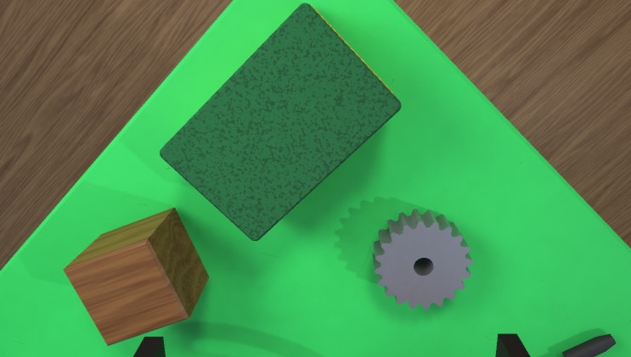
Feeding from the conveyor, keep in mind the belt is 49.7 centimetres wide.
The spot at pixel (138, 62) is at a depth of 100.7 centimetres.
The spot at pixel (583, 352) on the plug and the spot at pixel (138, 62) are 93.7 centimetres apart.
